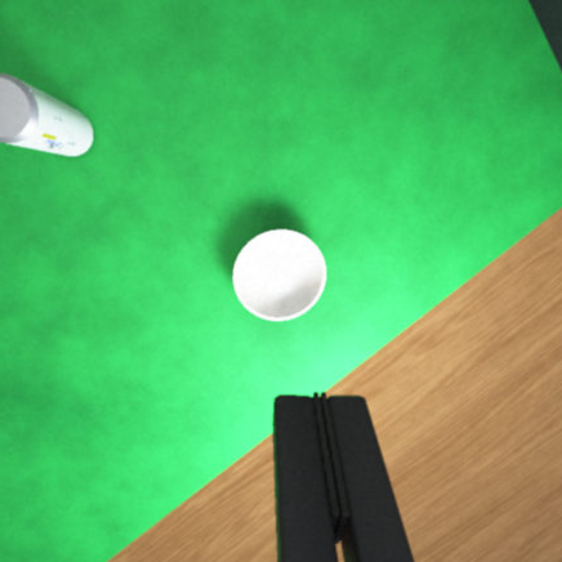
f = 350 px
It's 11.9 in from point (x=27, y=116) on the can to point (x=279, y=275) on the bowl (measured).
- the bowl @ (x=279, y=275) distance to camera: 17.8 in
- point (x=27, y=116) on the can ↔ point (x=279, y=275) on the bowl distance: 11.9 in
